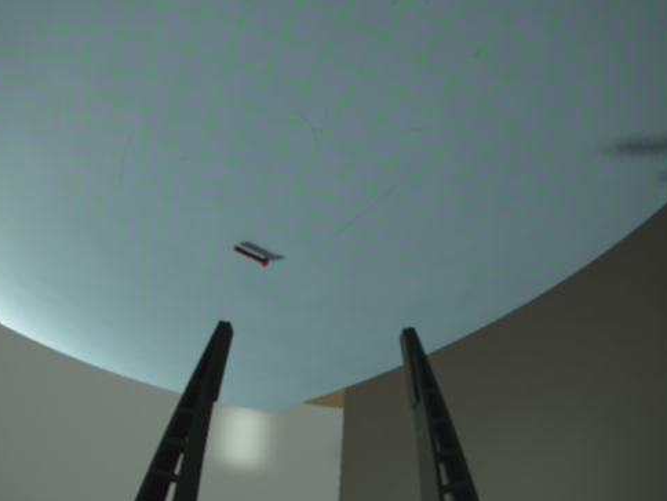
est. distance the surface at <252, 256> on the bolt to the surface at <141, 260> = 10.5 centimeters
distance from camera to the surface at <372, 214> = 17.8 centimeters
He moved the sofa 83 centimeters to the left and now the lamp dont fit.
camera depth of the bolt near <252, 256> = 20.6 centimeters
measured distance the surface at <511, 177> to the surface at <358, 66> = 10.1 centimeters
